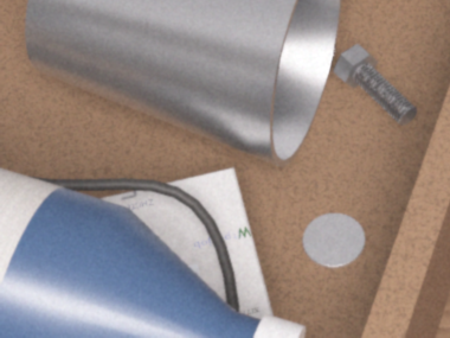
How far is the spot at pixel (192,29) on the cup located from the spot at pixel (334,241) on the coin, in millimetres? approximately 102 mm
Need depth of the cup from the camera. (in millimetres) approximately 599 mm
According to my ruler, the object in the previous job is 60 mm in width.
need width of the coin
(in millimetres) approximately 24 mm
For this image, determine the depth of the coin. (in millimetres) approximately 628 mm
